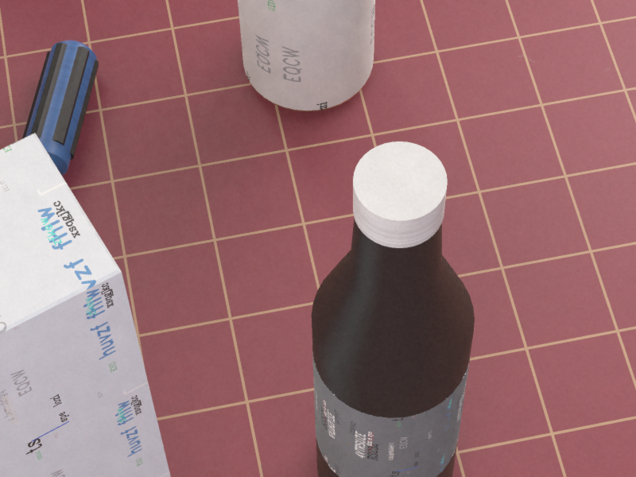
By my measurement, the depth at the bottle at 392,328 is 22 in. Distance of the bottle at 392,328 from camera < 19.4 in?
No.
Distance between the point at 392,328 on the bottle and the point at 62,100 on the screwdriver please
11.2 in.
